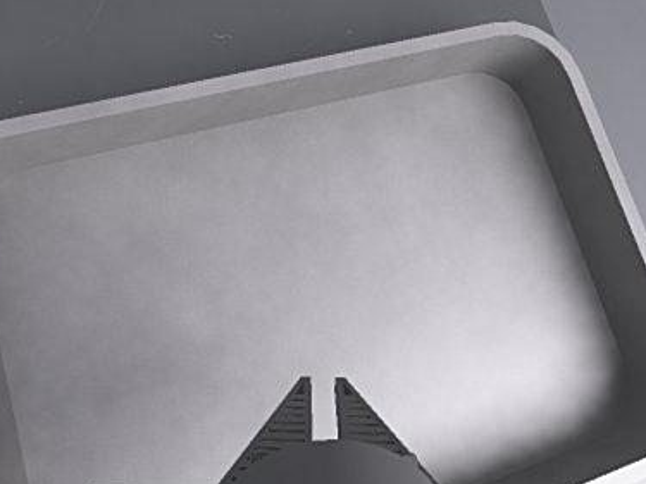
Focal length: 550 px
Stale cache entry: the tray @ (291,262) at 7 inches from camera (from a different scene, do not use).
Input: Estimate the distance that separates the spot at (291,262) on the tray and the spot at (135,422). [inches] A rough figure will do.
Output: 4 inches
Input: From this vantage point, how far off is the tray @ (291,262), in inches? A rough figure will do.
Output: 10 inches
